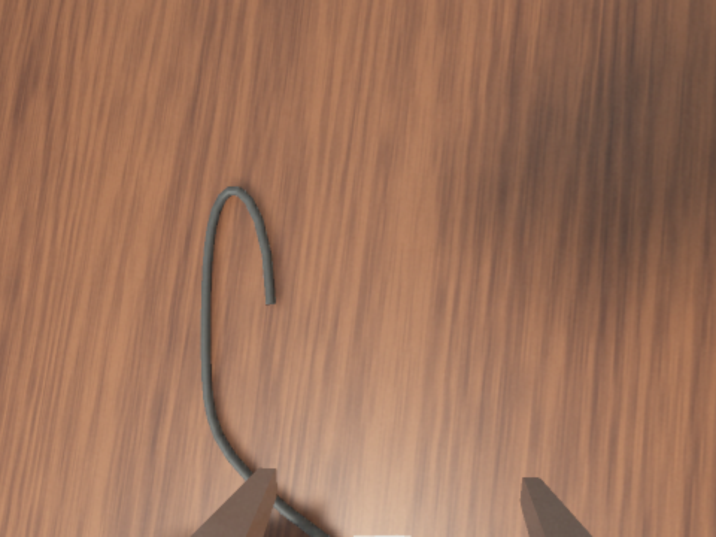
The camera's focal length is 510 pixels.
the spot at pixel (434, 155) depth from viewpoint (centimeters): 22
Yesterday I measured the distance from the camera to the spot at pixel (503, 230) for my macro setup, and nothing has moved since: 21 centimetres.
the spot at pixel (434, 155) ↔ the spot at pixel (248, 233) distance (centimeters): 9
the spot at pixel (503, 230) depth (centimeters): 21
